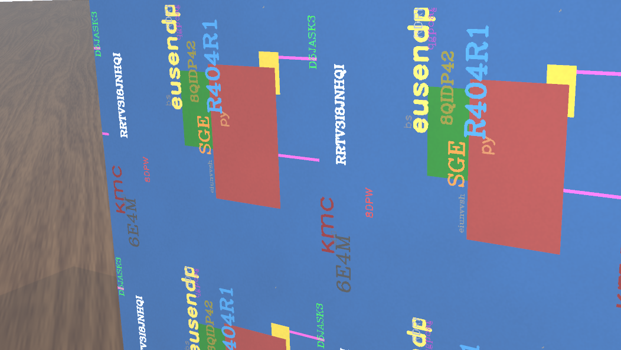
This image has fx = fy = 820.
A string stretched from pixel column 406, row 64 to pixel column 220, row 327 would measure 10 cm.
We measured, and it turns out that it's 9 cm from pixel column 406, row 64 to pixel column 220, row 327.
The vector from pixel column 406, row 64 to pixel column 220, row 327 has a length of 9 cm.
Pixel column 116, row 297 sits 38 cm from the camera.
